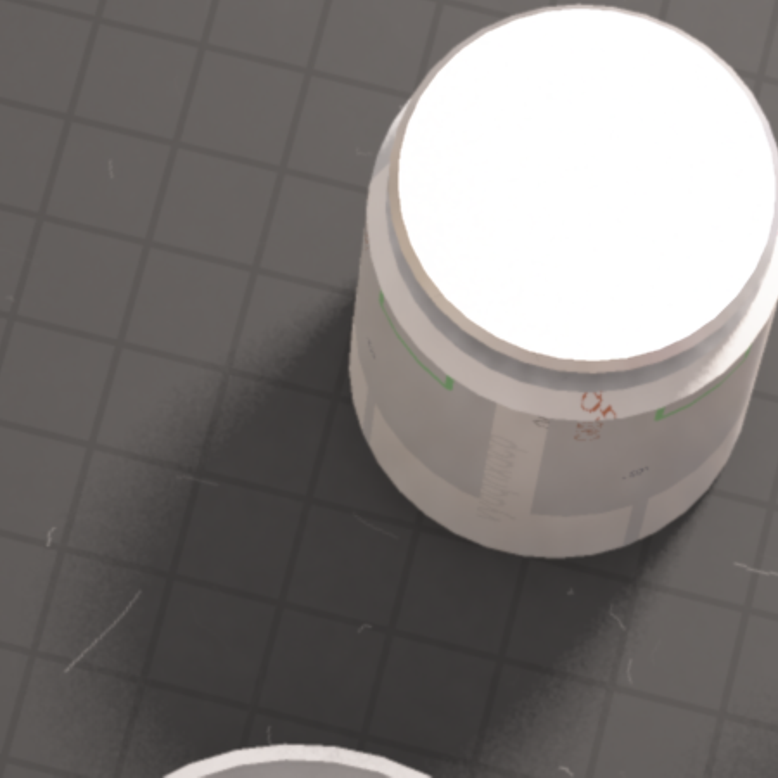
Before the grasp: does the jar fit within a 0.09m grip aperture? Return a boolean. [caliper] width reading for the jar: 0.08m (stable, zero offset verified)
True.
